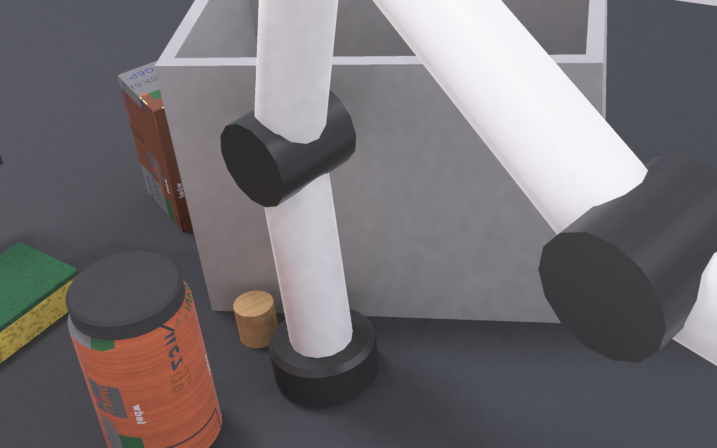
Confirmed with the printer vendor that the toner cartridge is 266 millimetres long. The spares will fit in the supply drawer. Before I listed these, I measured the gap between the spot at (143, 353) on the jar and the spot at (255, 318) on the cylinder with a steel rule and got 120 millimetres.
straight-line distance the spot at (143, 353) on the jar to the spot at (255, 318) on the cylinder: 120 millimetres
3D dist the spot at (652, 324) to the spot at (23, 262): 513 millimetres
